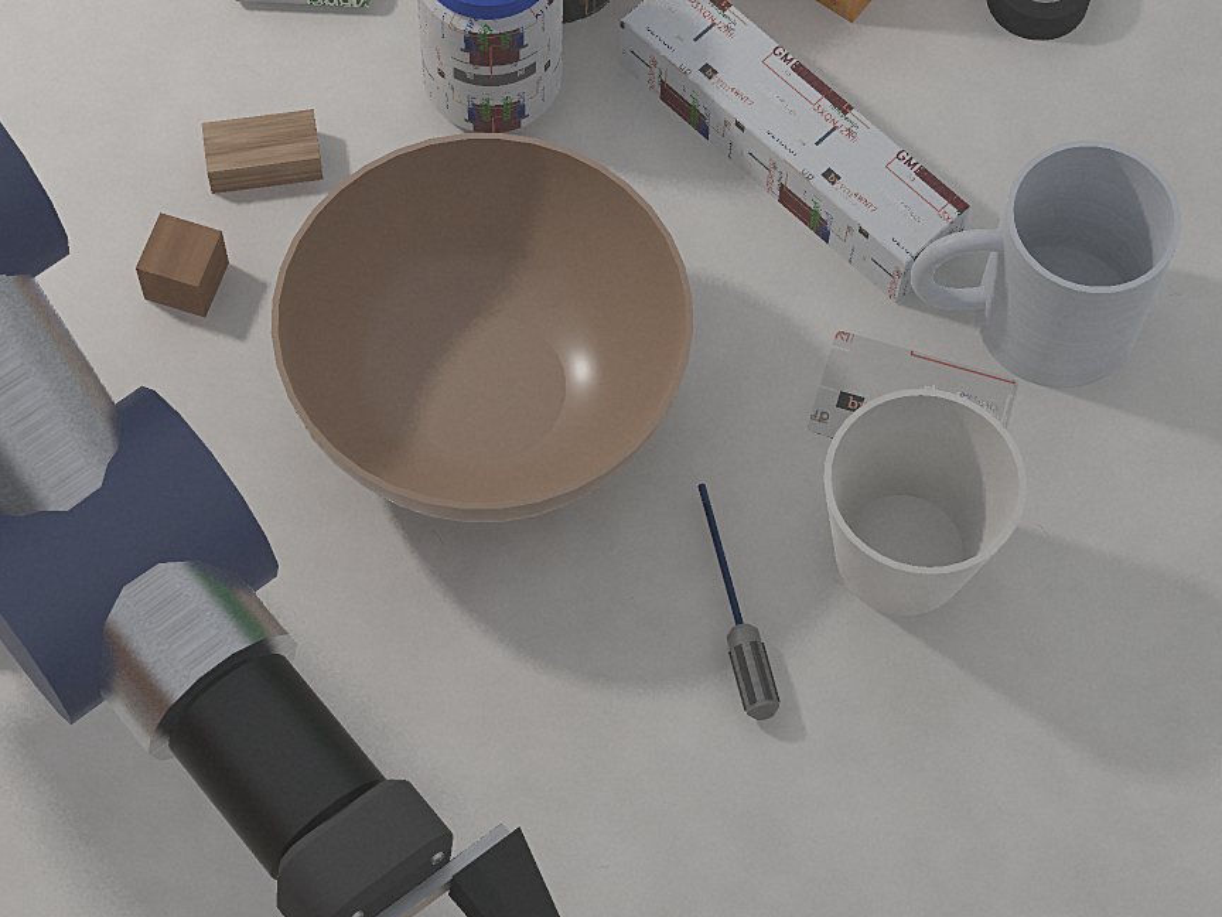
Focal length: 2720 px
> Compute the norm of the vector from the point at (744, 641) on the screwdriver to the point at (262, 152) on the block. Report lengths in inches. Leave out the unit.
12.9
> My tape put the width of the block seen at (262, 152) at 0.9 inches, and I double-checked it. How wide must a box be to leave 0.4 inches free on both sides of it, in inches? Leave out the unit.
1.7
